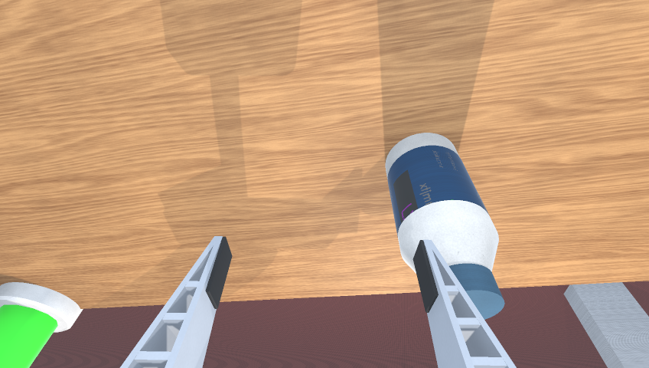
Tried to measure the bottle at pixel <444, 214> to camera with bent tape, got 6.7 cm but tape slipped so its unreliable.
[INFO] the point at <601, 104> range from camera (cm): 18.2
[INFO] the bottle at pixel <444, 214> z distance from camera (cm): 14.6
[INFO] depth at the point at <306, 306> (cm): 215.2
